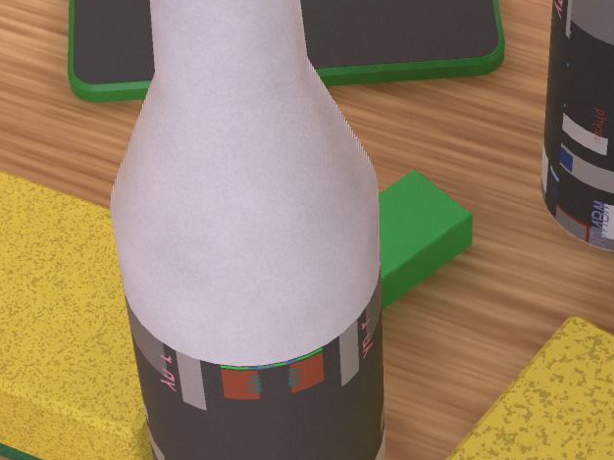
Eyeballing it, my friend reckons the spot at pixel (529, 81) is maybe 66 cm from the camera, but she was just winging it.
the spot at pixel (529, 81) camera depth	67.5 cm.
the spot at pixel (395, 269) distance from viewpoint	60.8 cm.
